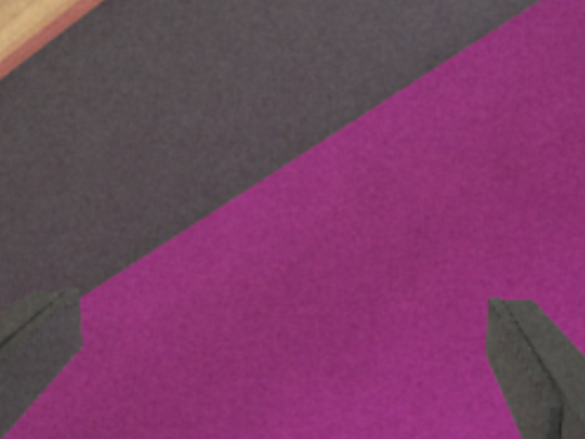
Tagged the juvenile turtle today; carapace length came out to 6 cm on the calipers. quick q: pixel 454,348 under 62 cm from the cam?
Yes.
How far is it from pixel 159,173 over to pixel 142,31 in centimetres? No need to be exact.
24 cm.
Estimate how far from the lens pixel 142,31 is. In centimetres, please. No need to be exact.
99 cm.
